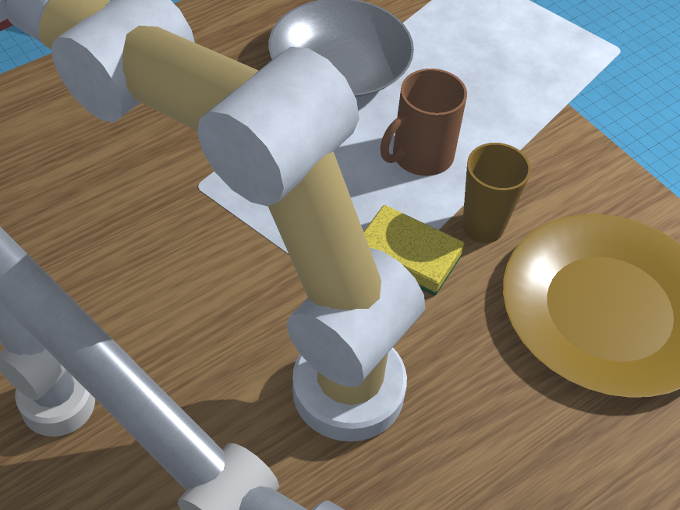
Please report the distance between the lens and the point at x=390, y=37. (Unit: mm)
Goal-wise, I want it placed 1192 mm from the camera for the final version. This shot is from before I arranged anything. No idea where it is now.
1288 mm.
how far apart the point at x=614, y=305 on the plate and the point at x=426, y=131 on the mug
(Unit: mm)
283 mm.
